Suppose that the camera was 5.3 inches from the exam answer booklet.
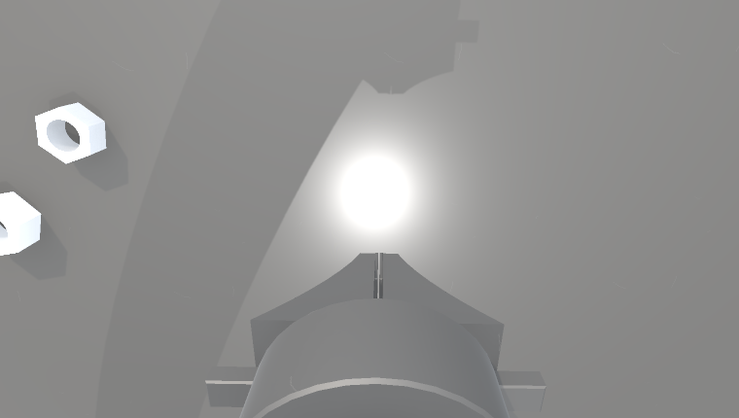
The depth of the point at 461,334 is 3.7 inches.
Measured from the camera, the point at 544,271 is 12.6 inches away.
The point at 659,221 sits 11.9 inches from the camera.
